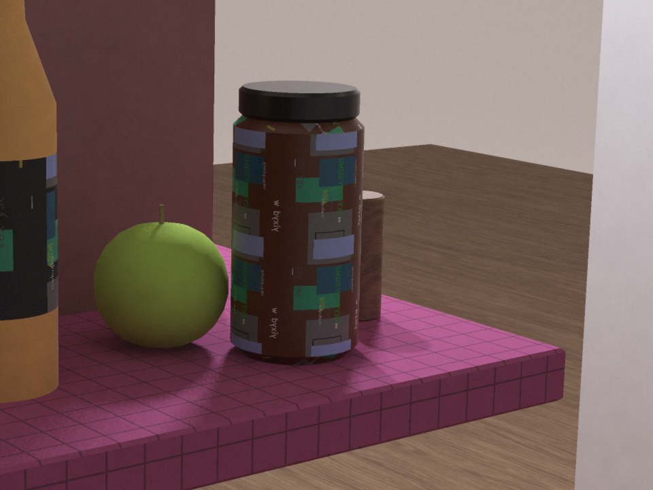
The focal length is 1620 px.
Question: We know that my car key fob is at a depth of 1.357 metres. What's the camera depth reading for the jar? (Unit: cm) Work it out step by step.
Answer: Physical size ≈ 6.7 cm
Edges: (232, 222), (361, 224)
Apparent size = √((361 − 232)² + (224 − 222)²) = 129 px
Depth = focal length × physical size ÷ apparent size = 1620 × 6.7 ÷ 129 = 84.1 cm
